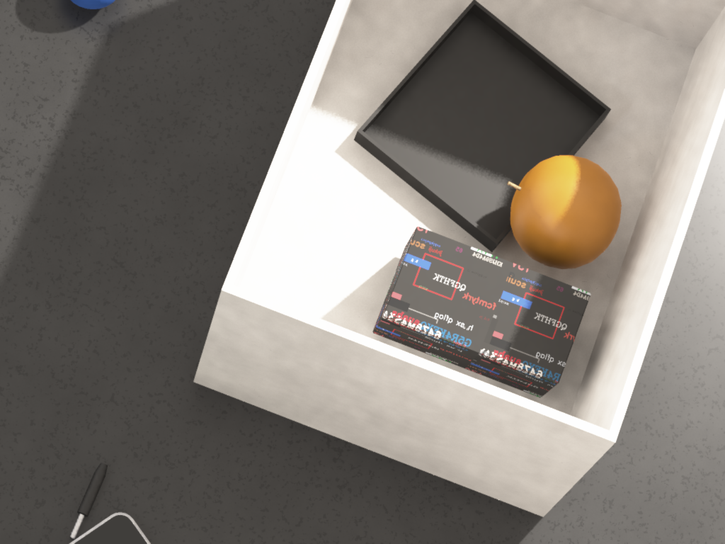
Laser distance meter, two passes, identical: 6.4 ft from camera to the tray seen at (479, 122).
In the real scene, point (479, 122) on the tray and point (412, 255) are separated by 0.5 ft, point to point.
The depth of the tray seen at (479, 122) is 6.4 ft.
